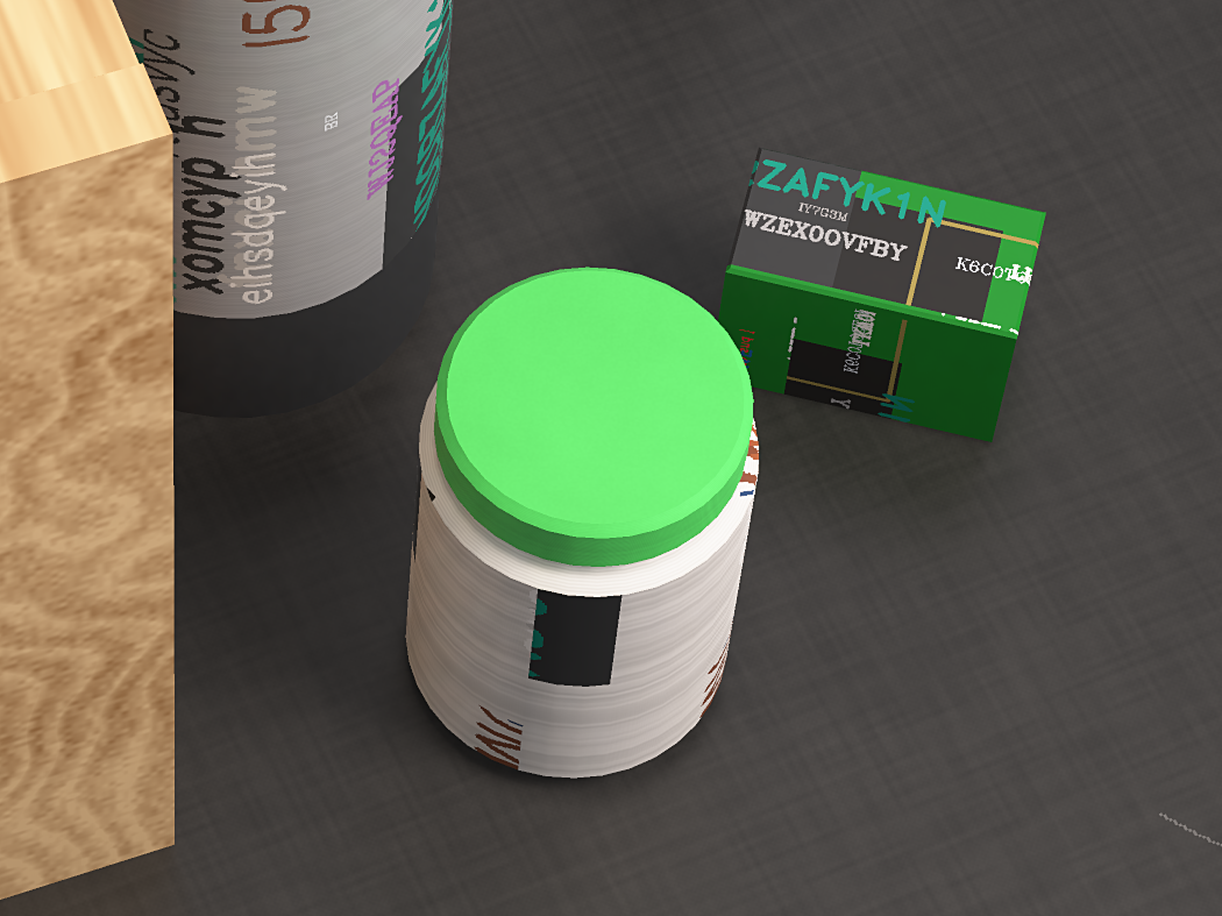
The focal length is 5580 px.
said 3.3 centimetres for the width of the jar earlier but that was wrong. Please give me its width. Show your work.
Depth ≈ 110.3 cm
Edge pixels: (414, 511), (746, 534)
Size in the image = sqrt((746 - 414)^2 + (534 - 511)^2) = 333 px
Physical size = depth * size in the image / focal length = 110.3 * 333 / 5580 = 6.6 cm
